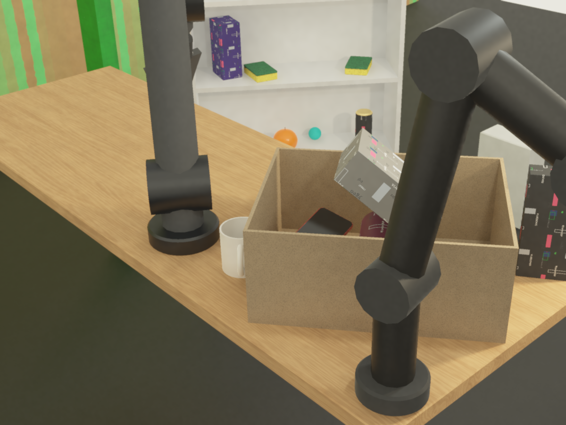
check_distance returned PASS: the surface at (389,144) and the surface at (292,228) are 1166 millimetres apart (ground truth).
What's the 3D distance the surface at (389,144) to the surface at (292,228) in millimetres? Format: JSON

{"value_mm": 1166}

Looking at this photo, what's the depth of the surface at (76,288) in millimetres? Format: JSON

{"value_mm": 2864}

